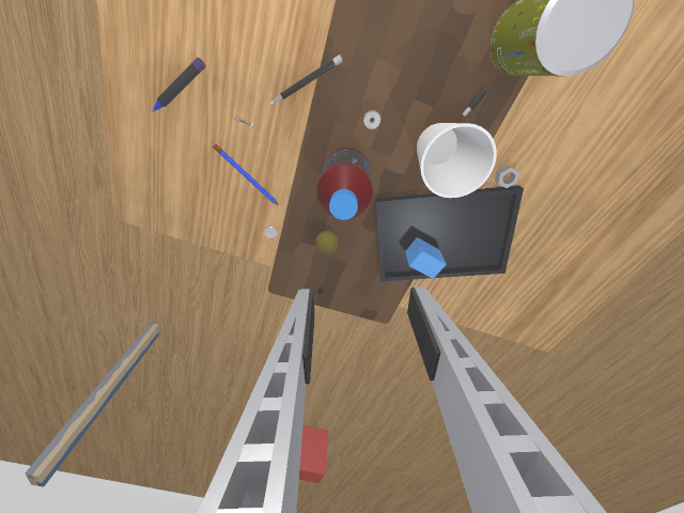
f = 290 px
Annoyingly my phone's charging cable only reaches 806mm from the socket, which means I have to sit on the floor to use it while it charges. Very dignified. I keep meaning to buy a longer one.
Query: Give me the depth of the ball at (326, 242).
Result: The distance between the lens and the ball at (326, 242) is 449mm.
